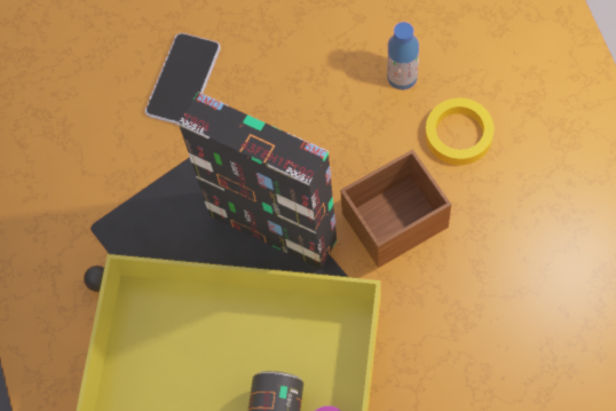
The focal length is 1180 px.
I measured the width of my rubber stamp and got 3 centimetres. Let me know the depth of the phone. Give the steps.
Physical size ~ 7.6 cm
Opposite edges: (162, 71), (204, 88)
Size in pixels = sqrt((204 - 162)**2 + (88 - 71)**2) = 45 px
Depth = focal length * physical size / size in pixels = 1180 * 7.6 / 45 = 199.3 cm
